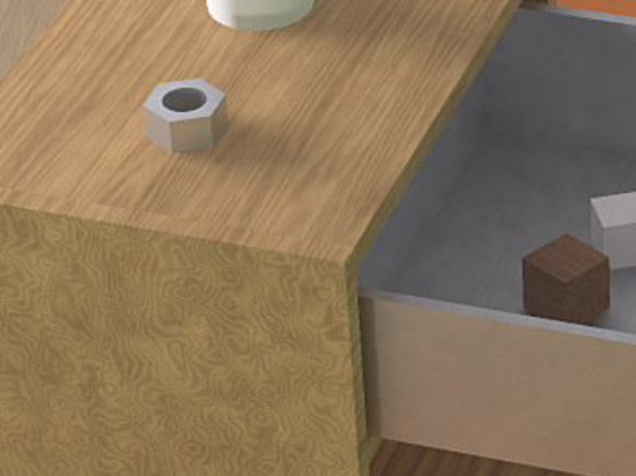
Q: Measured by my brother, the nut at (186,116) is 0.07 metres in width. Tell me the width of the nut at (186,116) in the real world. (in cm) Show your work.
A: Actual size = 7.0 cm (as stated)
Answer: 7.0 cm
